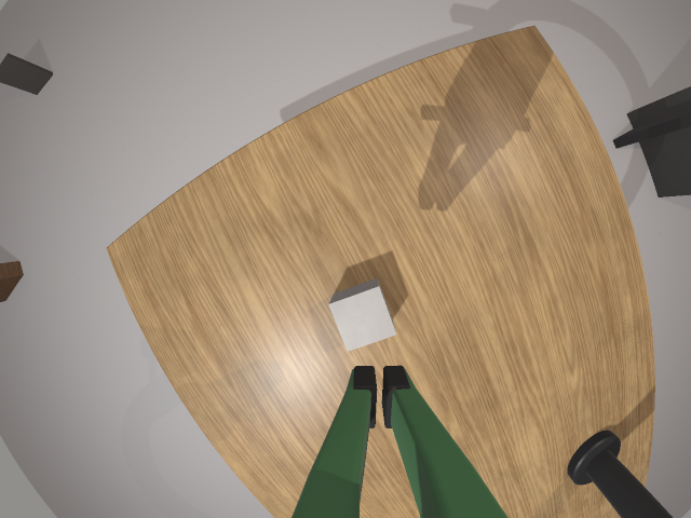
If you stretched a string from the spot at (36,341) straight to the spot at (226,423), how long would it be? 83.4 in
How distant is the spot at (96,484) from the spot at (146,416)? 47.9 in
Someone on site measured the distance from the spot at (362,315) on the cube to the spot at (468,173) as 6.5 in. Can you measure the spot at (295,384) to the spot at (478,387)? 7.6 in
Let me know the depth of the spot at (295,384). 12 in
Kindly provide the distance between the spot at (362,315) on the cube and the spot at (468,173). 6.5 in
